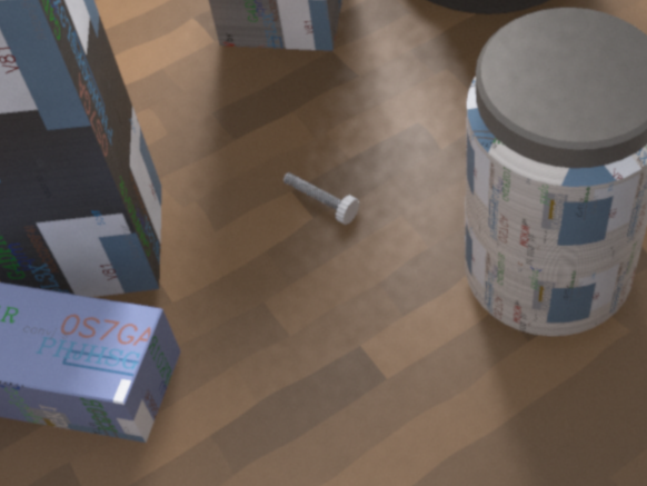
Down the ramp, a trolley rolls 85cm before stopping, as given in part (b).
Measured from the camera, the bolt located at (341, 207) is 53.6cm away.
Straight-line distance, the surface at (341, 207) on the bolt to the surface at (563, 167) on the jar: 16.4cm.
